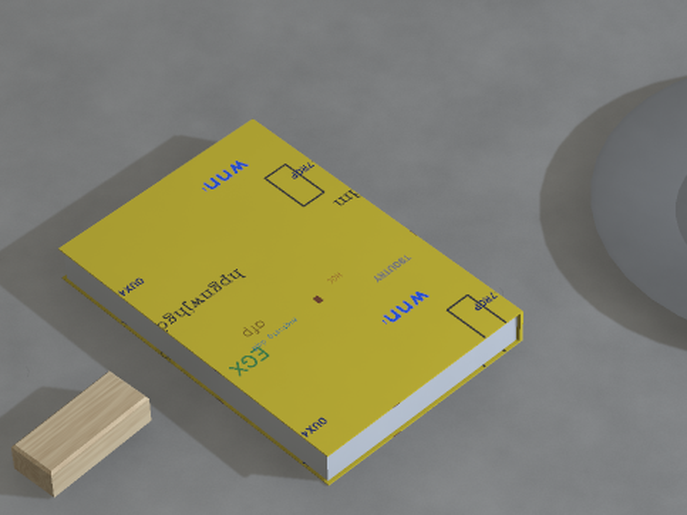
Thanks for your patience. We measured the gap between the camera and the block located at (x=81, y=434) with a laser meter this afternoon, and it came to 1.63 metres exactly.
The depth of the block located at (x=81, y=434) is 1.63 metres.
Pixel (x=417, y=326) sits 1.67 metres from the camera.
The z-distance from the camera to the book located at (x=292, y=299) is 1.68 metres.
